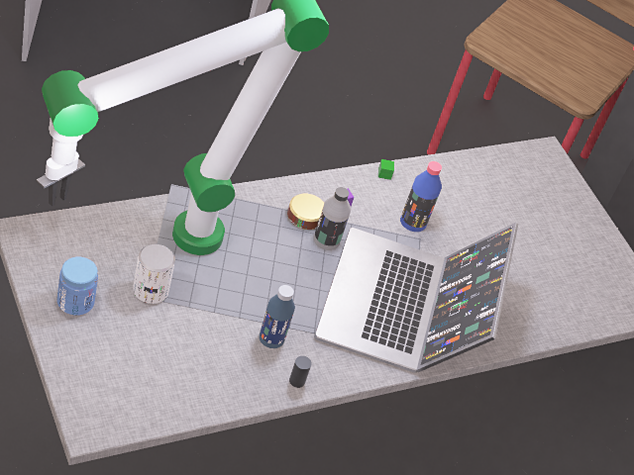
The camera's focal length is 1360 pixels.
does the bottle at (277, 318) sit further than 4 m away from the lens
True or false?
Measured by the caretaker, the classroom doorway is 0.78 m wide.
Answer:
false
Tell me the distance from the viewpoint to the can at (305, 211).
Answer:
roughly 3 m
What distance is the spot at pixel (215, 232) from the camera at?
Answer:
roughly 2.91 m
